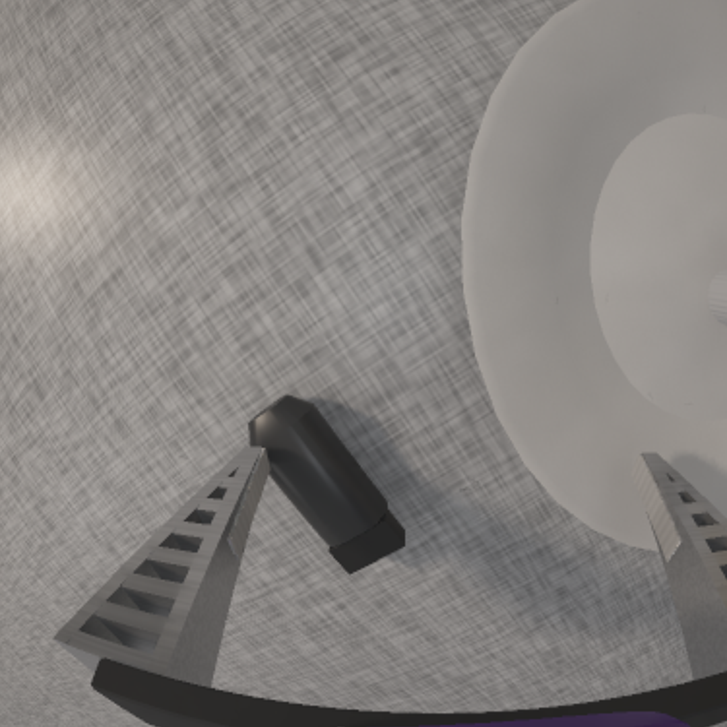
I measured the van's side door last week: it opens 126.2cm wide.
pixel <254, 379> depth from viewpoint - 12.4cm
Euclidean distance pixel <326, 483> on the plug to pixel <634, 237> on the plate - 10.4cm
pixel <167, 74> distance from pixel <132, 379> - 9.2cm
